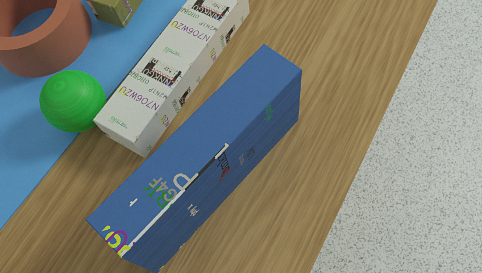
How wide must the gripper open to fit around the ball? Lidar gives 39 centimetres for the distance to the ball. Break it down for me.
Depth = 39.0 cm (as stated)
Edges: (42, 87), (97, 113)
Apparent span = sqrt((97 - 42)^2 + (113 - 87)^2) = 61 px
Focal length: about 430 px
Real span = depth * apparent span / focal length = 39.0 * 61 / 430 = 5.5 cm
